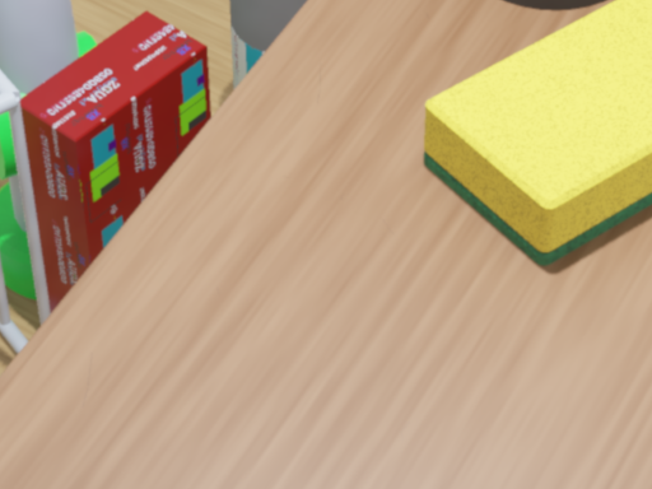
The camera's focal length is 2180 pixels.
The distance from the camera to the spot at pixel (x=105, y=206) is 105.8 centimetres.
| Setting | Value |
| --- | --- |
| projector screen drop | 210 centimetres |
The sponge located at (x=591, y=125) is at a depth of 77 centimetres.
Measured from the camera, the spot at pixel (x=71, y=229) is 106.5 centimetres away.
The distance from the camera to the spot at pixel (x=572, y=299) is 75.5 centimetres.
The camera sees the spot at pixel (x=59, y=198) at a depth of 105.5 centimetres.
